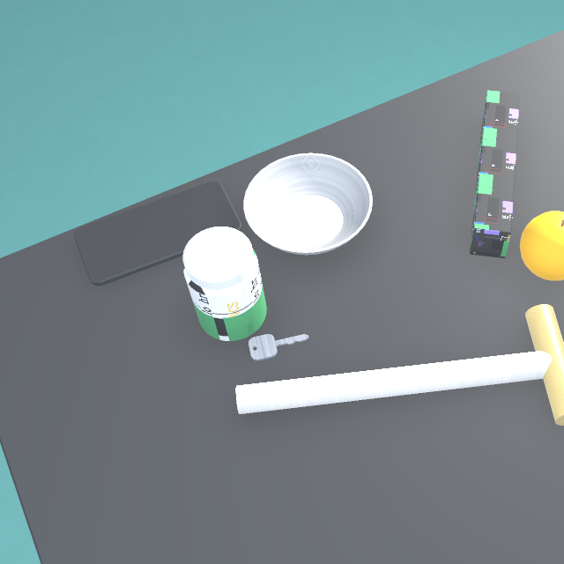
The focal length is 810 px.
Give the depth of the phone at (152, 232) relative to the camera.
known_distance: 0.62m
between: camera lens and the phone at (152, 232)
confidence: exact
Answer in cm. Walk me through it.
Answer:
Distance = 62.0 cm (as stated)
No estimate is needed, so the answer is 62.0 cm.
